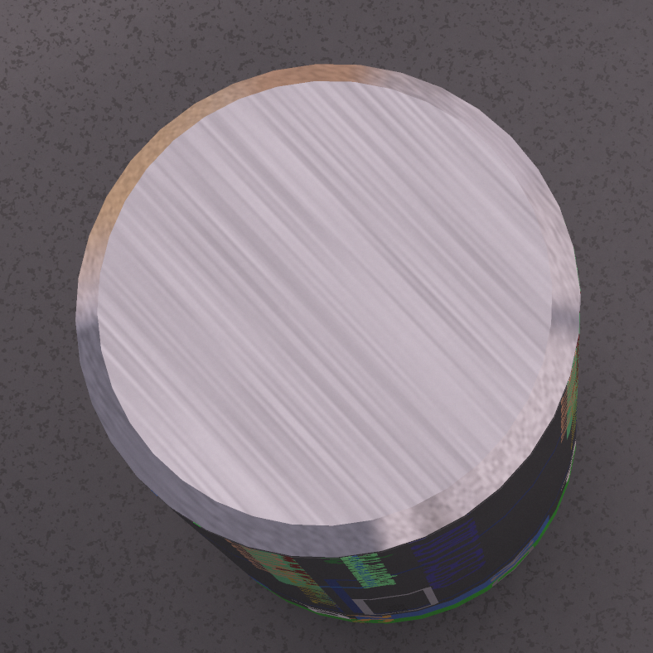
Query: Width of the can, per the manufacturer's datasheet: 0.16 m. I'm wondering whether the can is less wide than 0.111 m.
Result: No
